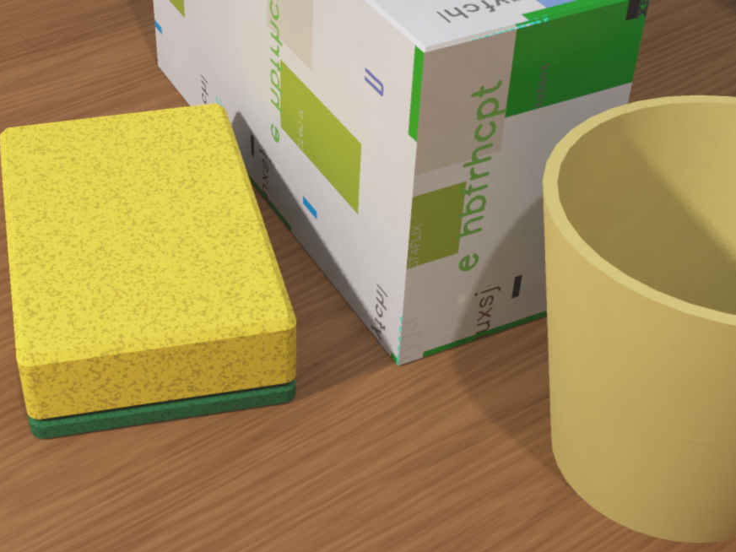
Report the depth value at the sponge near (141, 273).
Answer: roughly 323 millimeters
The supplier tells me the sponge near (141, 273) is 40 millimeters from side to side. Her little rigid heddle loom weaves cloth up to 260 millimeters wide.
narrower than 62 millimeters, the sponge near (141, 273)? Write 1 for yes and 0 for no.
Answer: 1
